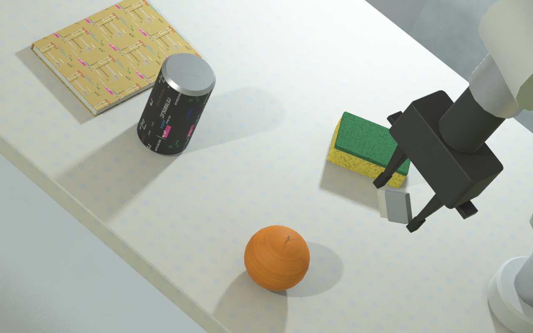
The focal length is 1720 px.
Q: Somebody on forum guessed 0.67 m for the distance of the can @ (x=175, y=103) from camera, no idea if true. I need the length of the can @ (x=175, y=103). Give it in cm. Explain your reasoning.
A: Depth ≈ 205.7 cm
Edge pixels: (156, 153), (196, 55)
Apparent size = √((196 − 156)² + (153 − 55)²) = 106 px
True size = depth × apparent size ÷ focal length = 205.7 × 106 ÷ 1720 = 12.7 cm
